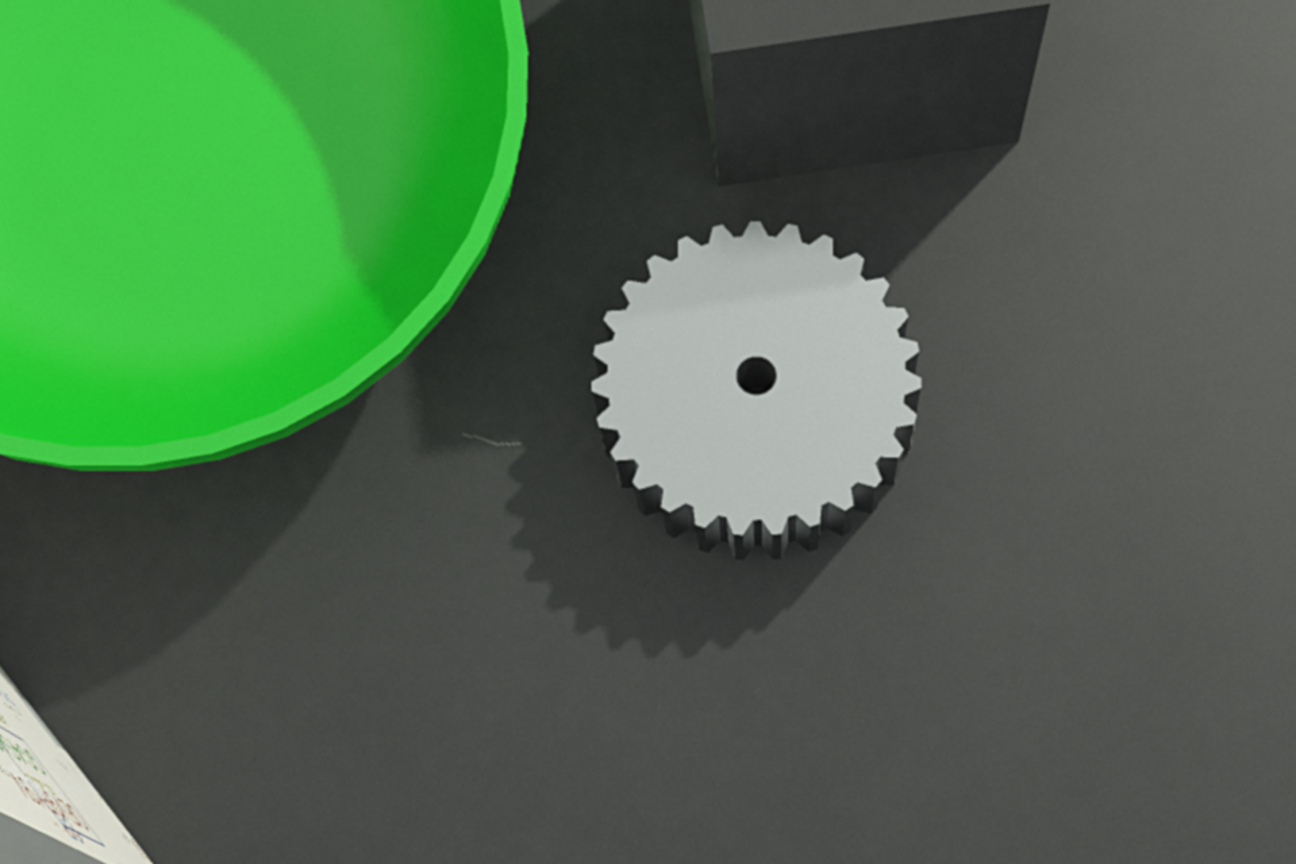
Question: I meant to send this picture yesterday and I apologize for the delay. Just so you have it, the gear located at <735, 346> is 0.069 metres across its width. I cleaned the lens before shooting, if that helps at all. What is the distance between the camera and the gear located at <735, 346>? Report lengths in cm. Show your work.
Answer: Physical size = 6.9 cm (as stated)
Opposite edges: (592, 390), (919, 390)
Size in the image = 919 − 592 = 327 px
Focal length ≈ 2520 px
Distance = focal length × physical size ÷ size in the image = 2520 × 6.9 ÷ 327 = 53.2 cm
